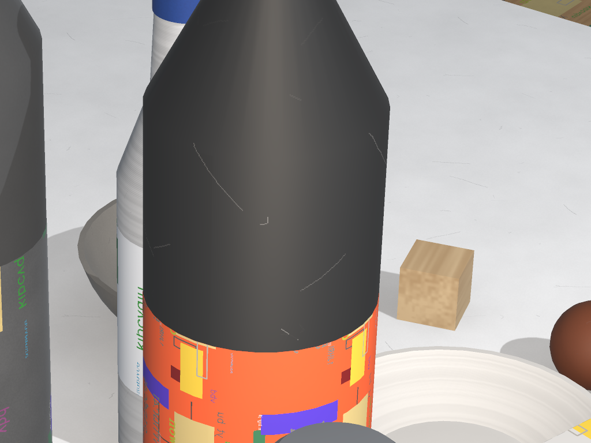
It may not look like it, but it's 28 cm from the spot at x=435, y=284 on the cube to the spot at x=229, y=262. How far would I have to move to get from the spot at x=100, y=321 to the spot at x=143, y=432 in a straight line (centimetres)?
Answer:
about 21 cm
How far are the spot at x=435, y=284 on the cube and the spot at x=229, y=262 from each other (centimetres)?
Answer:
28 cm
